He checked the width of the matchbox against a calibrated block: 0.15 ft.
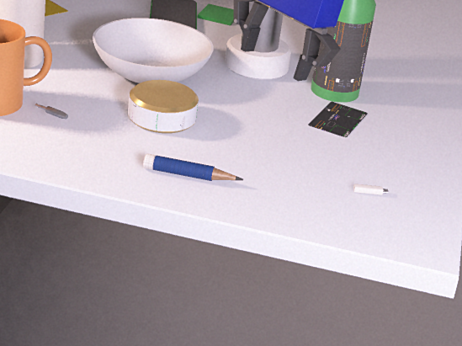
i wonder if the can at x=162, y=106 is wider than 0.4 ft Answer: no
